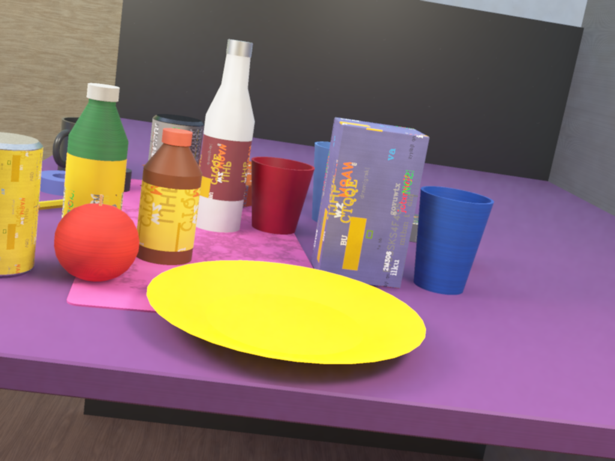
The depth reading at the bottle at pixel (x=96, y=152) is 29.4 inches.
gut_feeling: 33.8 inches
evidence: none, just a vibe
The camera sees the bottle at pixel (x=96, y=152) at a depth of 29.4 inches.
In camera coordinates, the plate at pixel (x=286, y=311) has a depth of 27.9 inches.
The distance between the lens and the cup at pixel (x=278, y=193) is 38.2 inches.
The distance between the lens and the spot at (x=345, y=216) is 32.2 inches.
